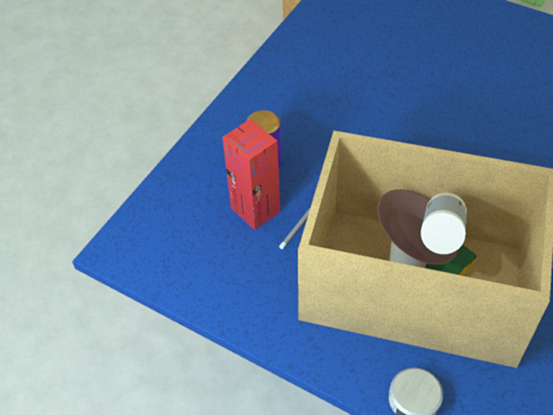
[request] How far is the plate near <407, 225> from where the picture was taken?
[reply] 4.4 feet
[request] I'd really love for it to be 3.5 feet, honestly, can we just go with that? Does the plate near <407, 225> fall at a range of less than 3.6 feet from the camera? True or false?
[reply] false
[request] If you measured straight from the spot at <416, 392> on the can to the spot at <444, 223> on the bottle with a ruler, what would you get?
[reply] 0.9 feet
